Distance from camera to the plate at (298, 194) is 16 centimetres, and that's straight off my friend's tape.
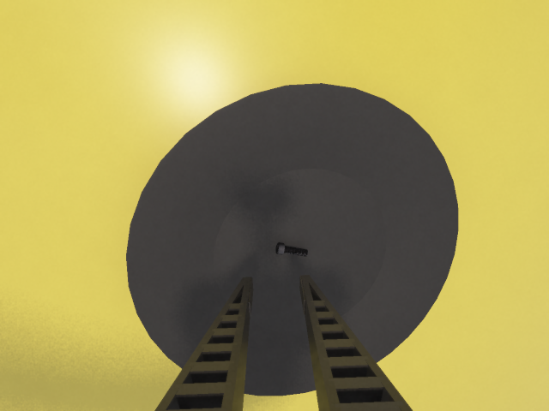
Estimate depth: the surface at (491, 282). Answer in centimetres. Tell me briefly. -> The range from the camera to the surface at (491, 282) is 22.3 centimetres.
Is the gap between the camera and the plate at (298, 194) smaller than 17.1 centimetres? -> Yes.
